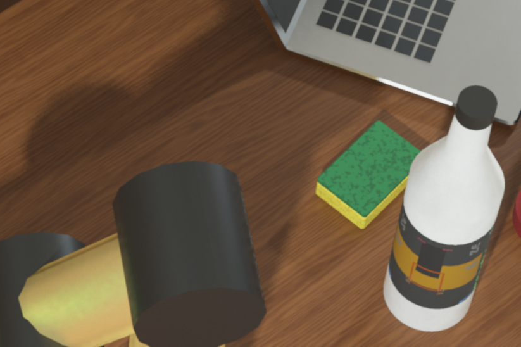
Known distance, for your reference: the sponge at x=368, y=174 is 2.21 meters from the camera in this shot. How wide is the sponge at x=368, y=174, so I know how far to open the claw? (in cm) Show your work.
Depth ≈ 221.0 cm (your figure)
Endpoints: (346, 150), (394, 198)
Apparent size = sqrt((394 - 346)^2 + (198 - 150)^2) = 68 px
Focal length ≈ 2290 px
Actual size = depth * apparent size / focal length = 221.0 * 68 / 2290 = 6.6 cm
